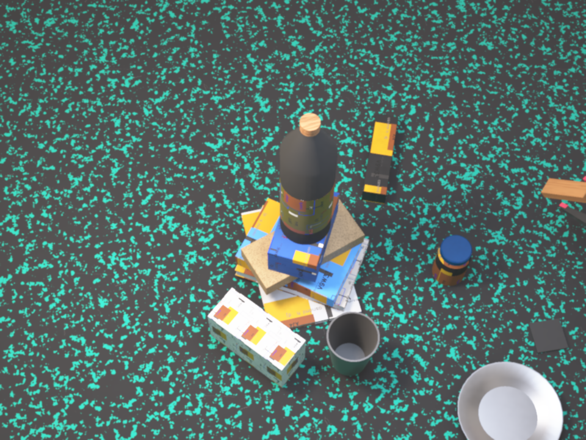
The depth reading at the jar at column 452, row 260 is 5.6 feet.
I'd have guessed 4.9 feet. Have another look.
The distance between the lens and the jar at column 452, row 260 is 5.6 feet.
